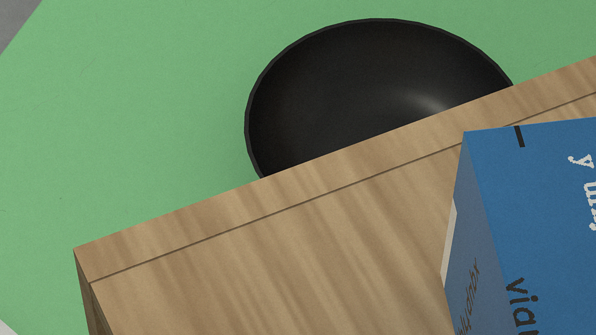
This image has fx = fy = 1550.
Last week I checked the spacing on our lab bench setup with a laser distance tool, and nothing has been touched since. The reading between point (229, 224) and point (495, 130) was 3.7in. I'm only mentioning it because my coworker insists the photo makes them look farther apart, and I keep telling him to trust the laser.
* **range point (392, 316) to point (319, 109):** 18.9in.
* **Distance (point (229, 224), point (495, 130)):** 3.7in.
